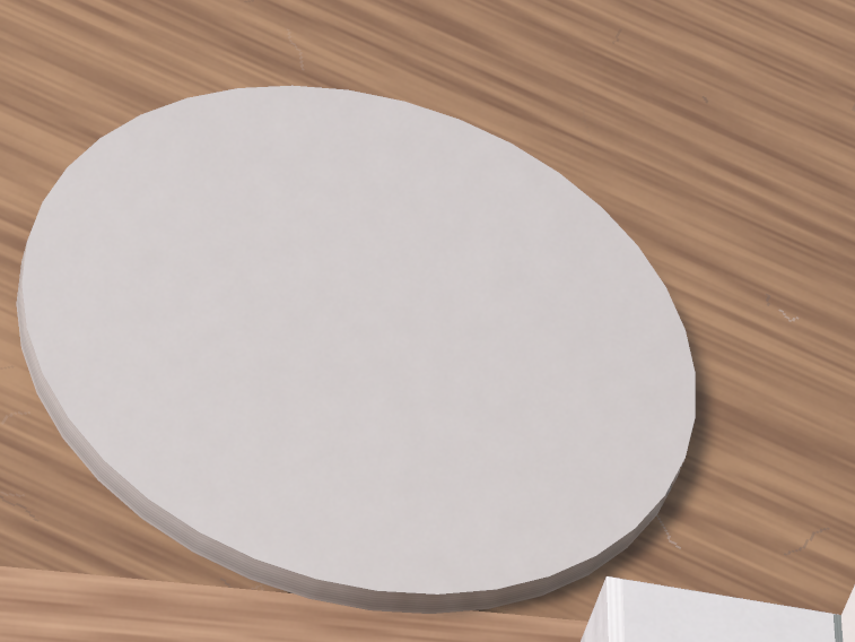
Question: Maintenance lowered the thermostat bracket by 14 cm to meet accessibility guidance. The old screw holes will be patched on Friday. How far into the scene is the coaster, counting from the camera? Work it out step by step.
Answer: Physical size ~ 9.5 cm
Endpoints: (27, 242), (685, 457)
Size in pixels = sqrt((685 - 27)**2 + (457 - 242)**2) = 692 px
Focal length ~ 5540 px
Depth = focal length * physical size / size in pixels = 5540 * 9.5 / 692 = 76.1 cm
